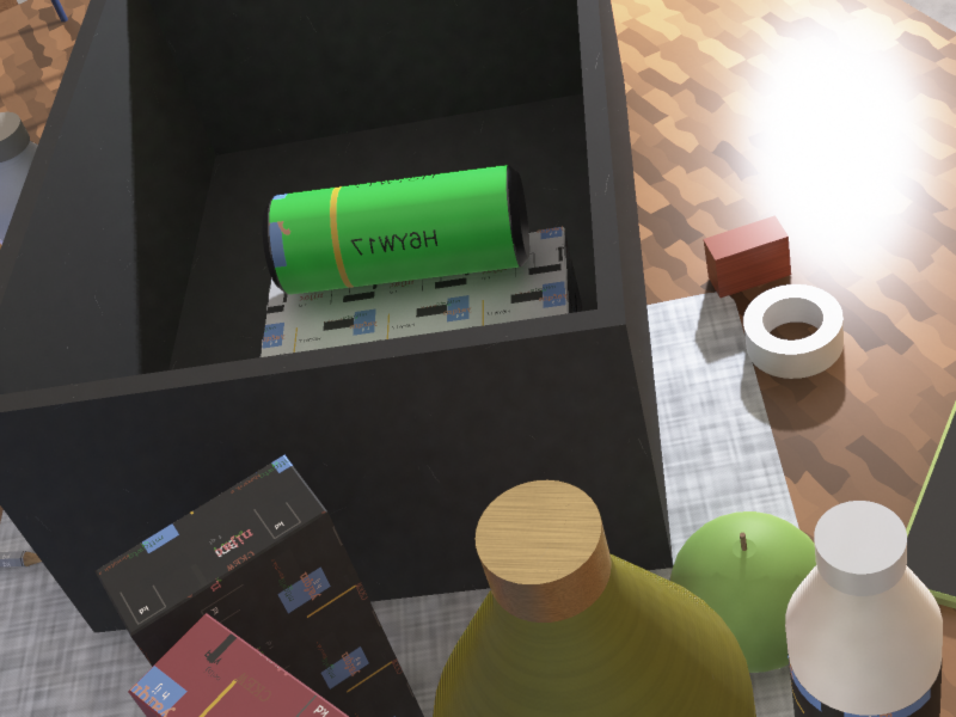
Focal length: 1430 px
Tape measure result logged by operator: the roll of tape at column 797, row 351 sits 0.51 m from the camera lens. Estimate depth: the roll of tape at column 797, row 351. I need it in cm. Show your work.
Depth ≈ 51.0 cm (as stated)
So the depth is 51.0 cm.
